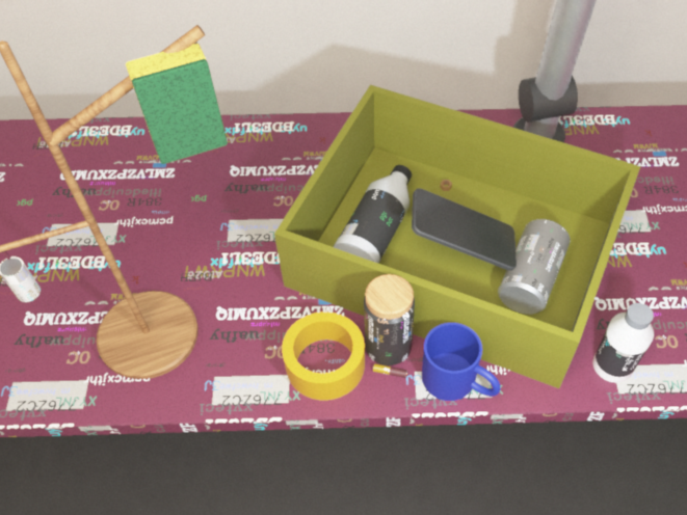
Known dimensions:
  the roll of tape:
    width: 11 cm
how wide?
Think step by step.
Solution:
Real size ≈ 11.0 cm, as given
There's nothing to calculate: the width is 11.0 cm.
